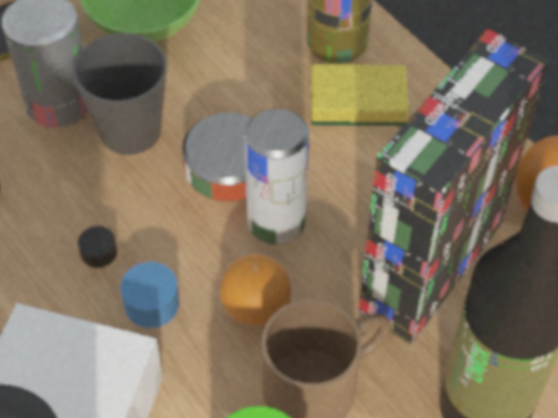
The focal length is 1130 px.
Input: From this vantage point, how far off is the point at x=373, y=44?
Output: Around 116 cm.
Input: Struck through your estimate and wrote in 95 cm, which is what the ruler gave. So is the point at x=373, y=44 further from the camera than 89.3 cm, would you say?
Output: Yes.
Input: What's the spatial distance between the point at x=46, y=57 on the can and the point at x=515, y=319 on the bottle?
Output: Around 40.6 cm.
